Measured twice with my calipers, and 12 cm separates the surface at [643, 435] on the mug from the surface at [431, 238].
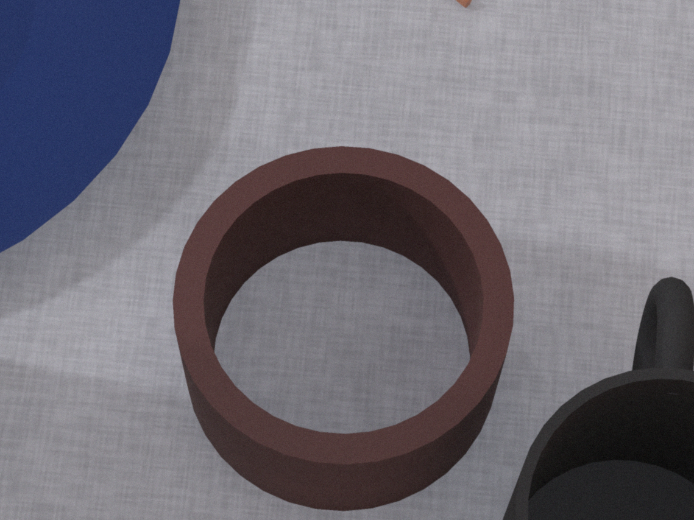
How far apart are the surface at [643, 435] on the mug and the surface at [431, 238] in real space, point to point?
12 cm
